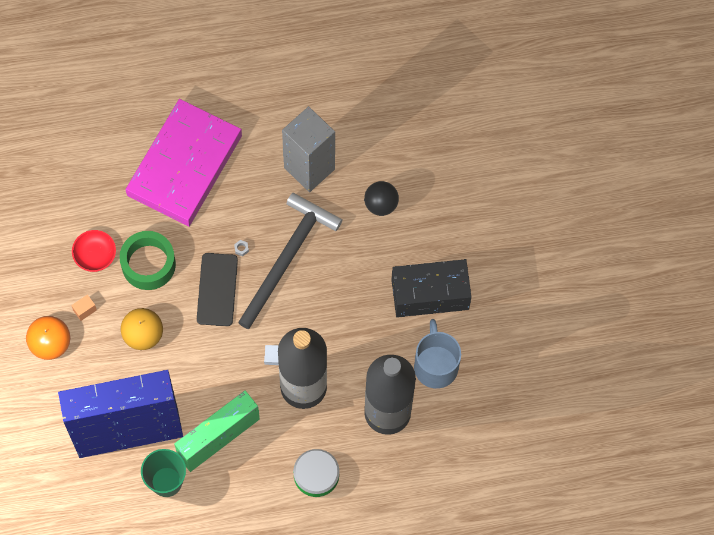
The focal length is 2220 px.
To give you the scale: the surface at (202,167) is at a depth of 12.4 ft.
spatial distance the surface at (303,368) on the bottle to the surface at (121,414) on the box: 1 ft
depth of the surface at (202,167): 12.4 ft
